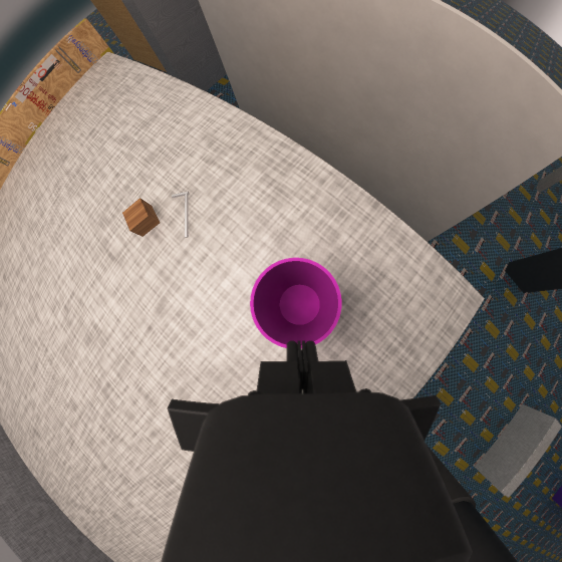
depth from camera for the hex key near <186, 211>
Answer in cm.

about 35.8 centimetres

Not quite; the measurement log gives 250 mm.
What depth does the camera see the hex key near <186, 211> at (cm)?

25 centimetres

